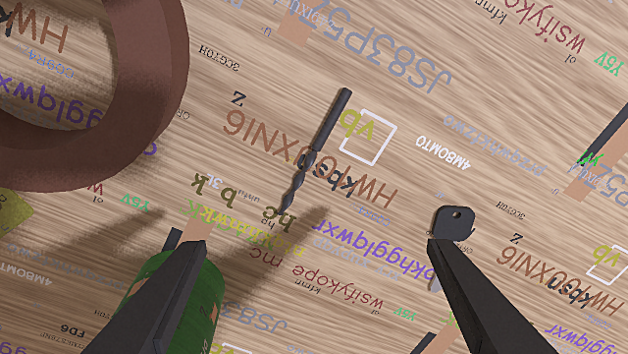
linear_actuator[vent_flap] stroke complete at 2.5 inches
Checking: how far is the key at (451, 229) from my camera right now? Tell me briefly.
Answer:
I'd estimate 7.4 inches.
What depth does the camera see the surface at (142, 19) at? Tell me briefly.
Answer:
It's 5 inches away.
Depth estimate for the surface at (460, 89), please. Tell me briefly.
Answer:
The surface at (460, 89) sits about 6.4 inches away.
